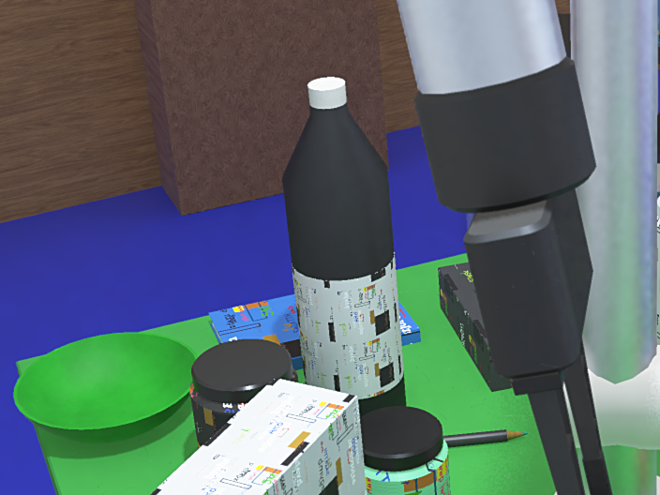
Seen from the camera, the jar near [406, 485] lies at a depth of 109.9 centimeters.
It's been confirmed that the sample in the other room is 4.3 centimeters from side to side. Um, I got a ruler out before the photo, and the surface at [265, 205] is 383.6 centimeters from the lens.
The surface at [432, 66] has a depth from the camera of 55.6 centimeters.
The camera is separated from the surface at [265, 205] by 383.6 centimeters.
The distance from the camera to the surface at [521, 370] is 54.5 centimeters.
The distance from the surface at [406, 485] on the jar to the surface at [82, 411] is 39.6 centimeters.
